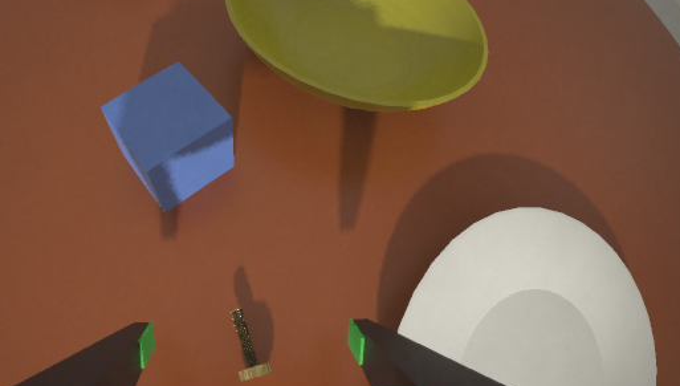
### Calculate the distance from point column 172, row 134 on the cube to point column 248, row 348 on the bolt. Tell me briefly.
That's roughly 0.097 m.

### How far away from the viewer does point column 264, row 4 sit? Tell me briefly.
I'd estimate 0.239 m.

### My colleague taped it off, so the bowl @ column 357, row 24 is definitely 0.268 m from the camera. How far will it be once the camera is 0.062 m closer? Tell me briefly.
That comes to 0.206 m.

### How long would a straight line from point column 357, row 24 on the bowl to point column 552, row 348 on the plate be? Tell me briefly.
It comes to 0.24 m.

